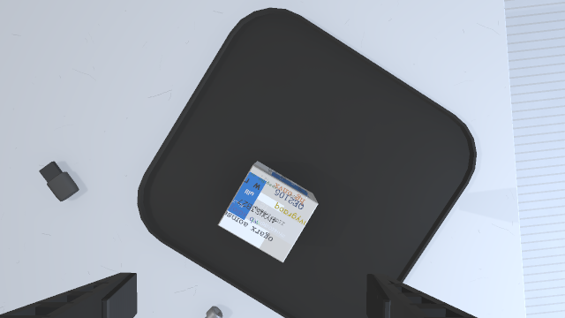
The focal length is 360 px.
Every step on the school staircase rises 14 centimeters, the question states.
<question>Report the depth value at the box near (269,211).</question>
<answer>30.5 centimeters</answer>
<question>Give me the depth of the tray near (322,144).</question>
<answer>35.9 centimeters</answer>
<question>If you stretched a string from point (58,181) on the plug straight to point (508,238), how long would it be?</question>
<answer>46 centimeters</answer>
